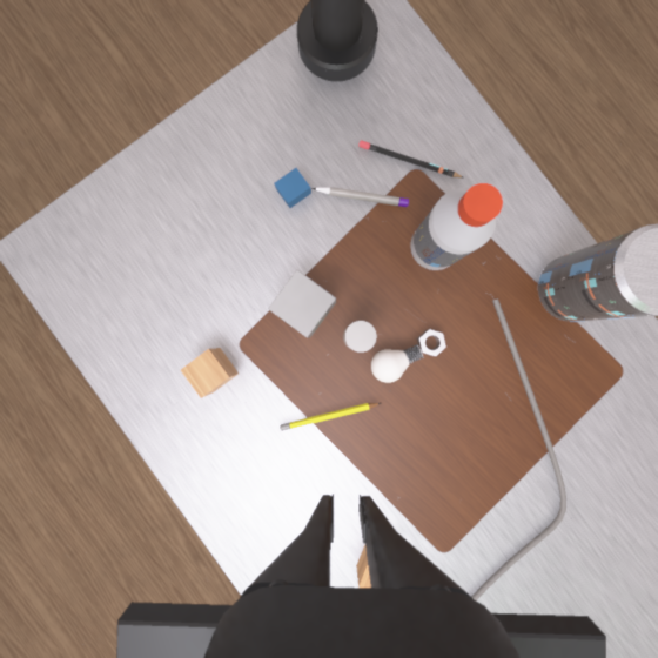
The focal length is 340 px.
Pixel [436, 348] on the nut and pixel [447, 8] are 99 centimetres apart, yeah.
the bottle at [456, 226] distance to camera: 23 centimetres
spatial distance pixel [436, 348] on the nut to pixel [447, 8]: 99 centimetres
